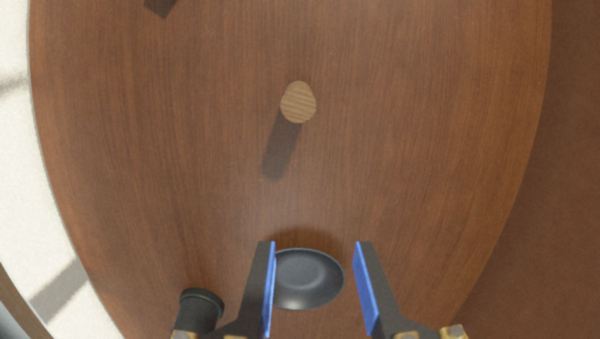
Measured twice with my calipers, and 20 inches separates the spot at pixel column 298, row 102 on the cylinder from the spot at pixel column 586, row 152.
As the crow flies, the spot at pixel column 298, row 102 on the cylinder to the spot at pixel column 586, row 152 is 20 inches.
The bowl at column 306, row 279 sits 16.8 inches from the camera.
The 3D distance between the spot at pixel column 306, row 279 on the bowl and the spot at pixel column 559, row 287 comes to 19.5 inches.
